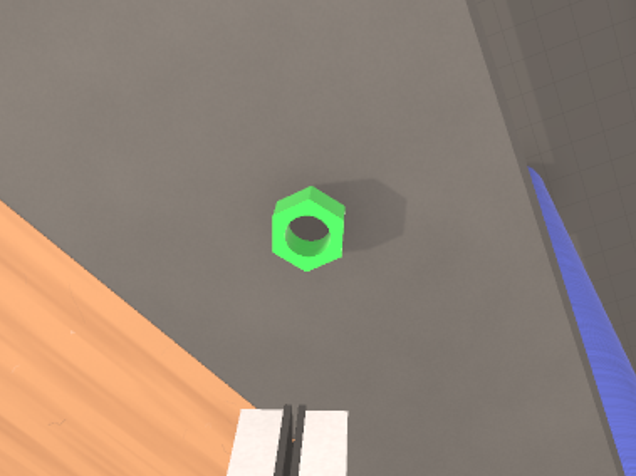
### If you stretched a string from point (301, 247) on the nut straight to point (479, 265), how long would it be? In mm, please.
44 mm

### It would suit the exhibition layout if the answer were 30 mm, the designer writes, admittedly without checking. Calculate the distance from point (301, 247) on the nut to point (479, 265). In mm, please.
44 mm

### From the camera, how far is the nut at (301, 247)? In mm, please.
194 mm

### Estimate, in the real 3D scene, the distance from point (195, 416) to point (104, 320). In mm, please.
37 mm

